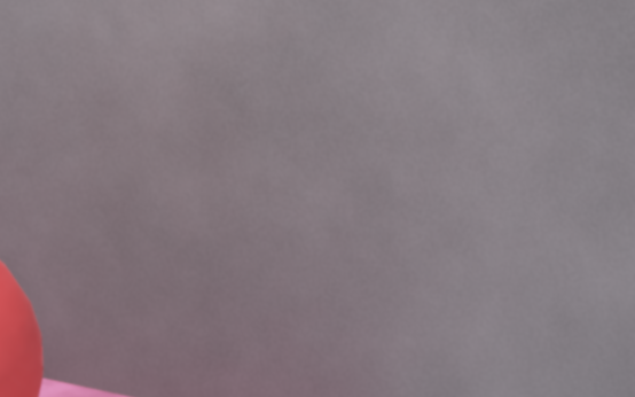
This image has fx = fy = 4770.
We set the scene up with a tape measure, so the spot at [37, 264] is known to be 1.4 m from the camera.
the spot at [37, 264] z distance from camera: 1.4 m
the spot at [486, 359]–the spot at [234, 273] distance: 0.085 m
